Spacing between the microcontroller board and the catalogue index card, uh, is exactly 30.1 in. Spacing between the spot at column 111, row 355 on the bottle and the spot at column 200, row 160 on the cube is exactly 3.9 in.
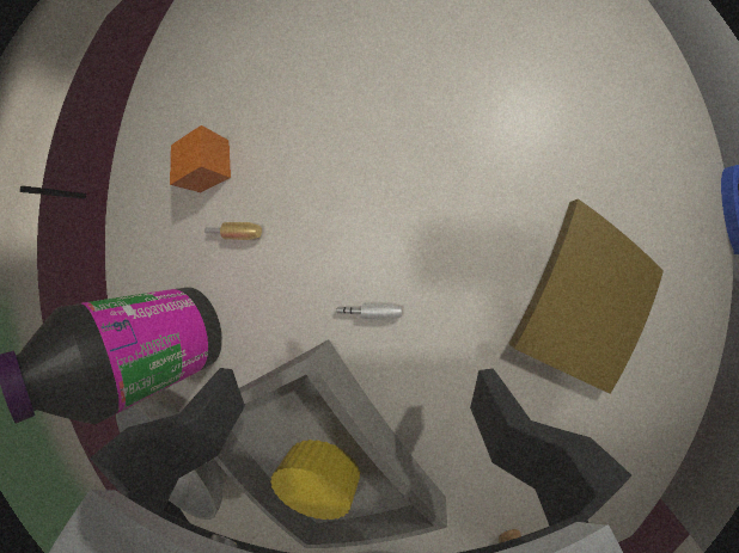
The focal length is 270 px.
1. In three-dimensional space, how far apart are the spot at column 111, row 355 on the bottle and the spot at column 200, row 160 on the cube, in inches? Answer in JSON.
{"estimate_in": 3.9}
